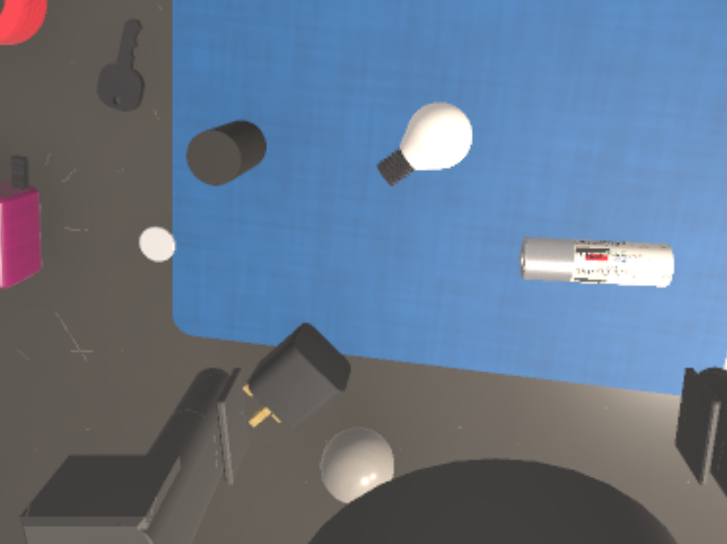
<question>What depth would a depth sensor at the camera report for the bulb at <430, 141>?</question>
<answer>29 centimetres.</answer>
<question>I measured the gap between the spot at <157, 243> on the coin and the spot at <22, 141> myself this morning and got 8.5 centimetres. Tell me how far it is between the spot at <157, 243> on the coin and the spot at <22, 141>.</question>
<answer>8.5 centimetres</answer>
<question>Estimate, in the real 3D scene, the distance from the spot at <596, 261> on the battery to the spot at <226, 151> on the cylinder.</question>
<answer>17.8 centimetres</answer>
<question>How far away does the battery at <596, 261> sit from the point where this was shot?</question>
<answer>The depth is 30.8 centimetres.</answer>
